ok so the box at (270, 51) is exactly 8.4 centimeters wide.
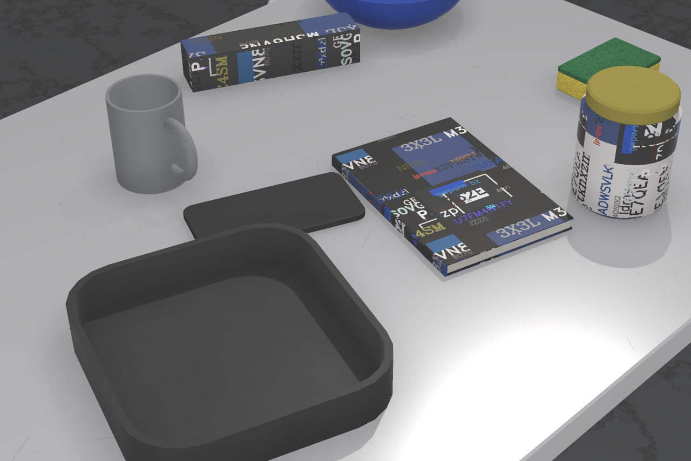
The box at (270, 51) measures 8.4 centimeters across.
